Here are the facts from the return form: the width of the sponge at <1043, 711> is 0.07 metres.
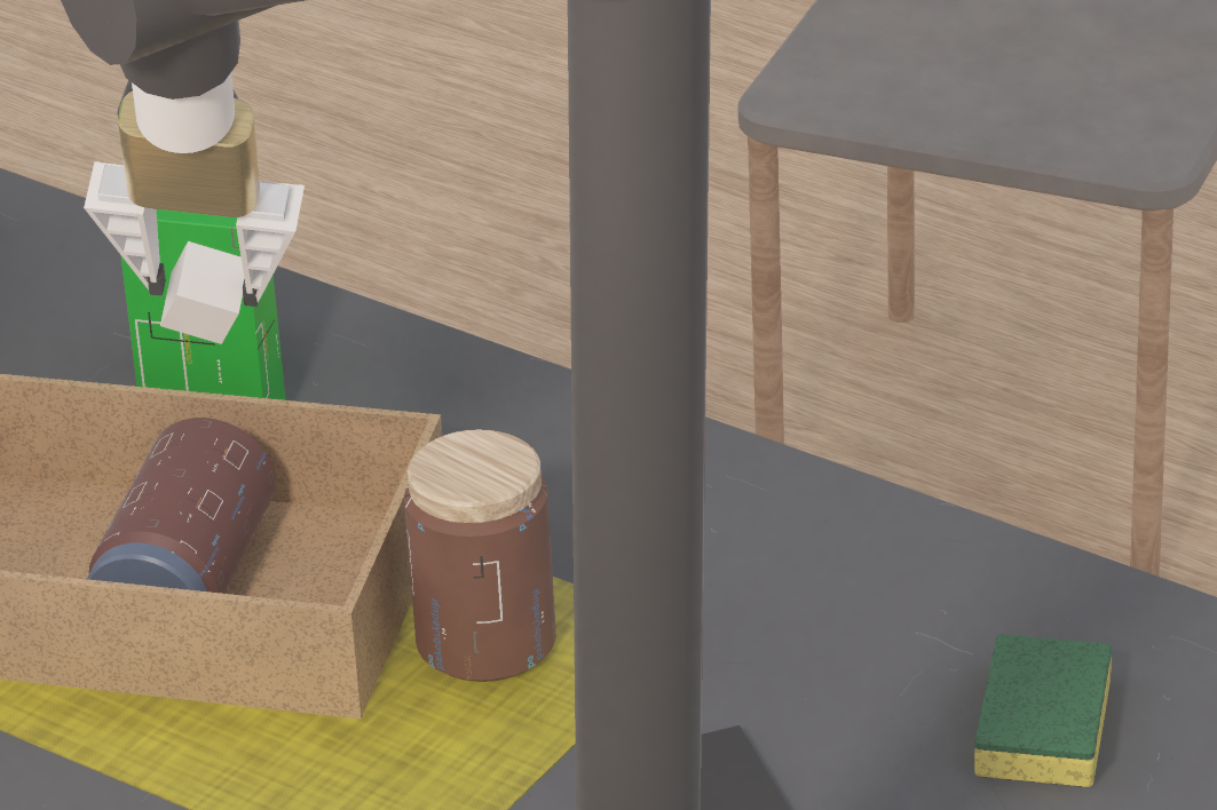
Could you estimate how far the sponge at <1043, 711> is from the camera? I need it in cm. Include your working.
Physical size ≈ 7.0 cm (your figure)
Endpoints: (982, 704), (1104, 716)
Apparent size = sqrt((1104 - 982)^2 + (716 - 704)^2) = 123 px
Focal length ≈ 4180 px
Distance = focal length * physical size / apparent size = 4180 * 7.0 / 123 = 237.9 cm
